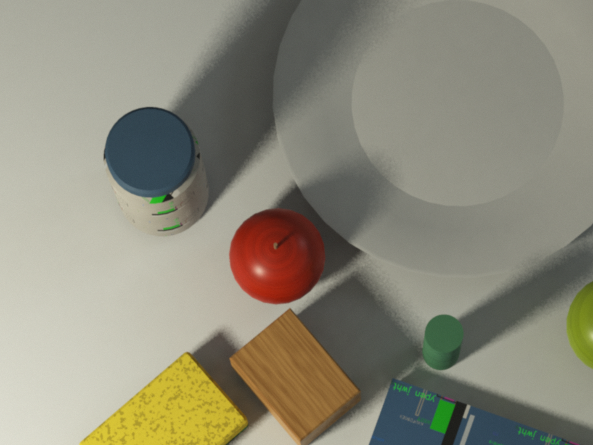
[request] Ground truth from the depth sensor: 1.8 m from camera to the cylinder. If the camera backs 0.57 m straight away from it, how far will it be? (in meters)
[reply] That comes to 2.37 m.
